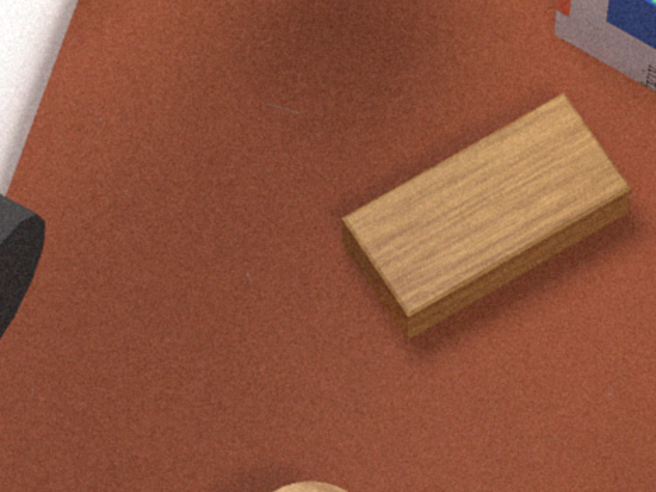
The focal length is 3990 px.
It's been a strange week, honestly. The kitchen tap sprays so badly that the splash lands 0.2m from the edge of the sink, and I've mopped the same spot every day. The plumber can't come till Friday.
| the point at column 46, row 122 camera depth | 1.9m |
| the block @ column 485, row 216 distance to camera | 1.8m |
